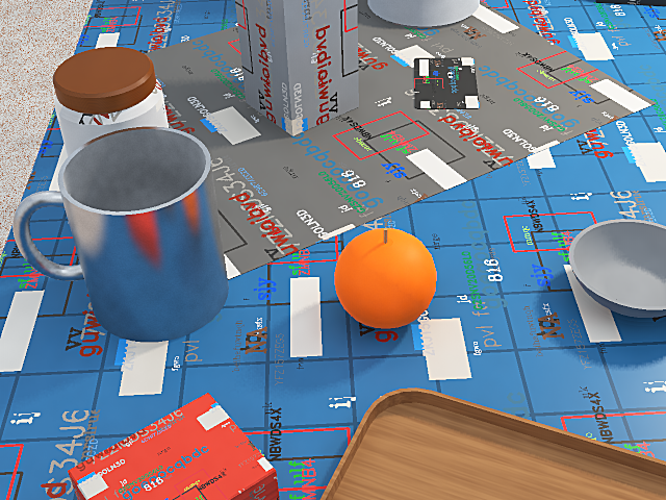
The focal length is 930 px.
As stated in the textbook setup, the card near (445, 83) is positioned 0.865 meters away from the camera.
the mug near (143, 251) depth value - 0.572 meters
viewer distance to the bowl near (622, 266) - 0.661 meters
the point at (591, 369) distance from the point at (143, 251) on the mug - 0.292 meters
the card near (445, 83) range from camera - 0.865 meters
